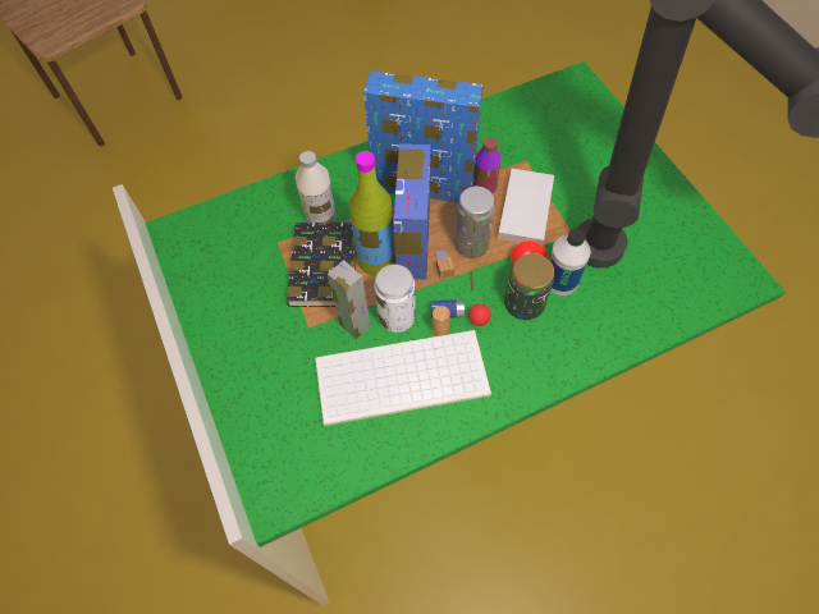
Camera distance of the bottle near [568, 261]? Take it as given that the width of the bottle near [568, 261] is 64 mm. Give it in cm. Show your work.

Real size ≈ 6.4 cm (from the question)
Opposite edges: (550, 255), (584, 267)
Size in the image = √((584 - 550)² + (267 - 255)²) = 36 px
Focal length ≈ 660 px
Depth = focal length · real size / size in the image = 660 · 6.4 / 36 = 117.3 cm
